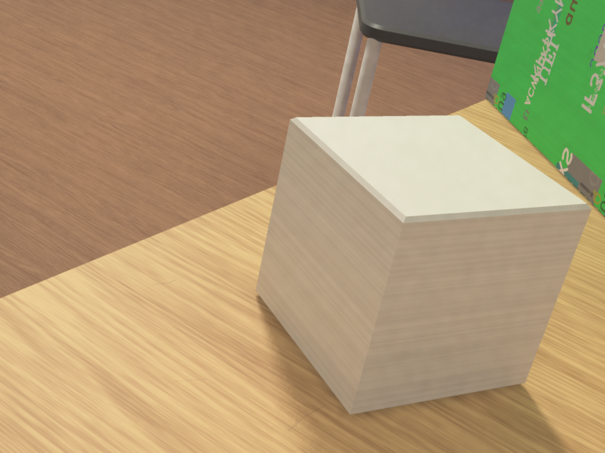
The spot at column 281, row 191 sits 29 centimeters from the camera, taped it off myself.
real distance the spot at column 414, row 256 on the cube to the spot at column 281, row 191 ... 6 centimeters
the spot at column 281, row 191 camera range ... 29 centimeters
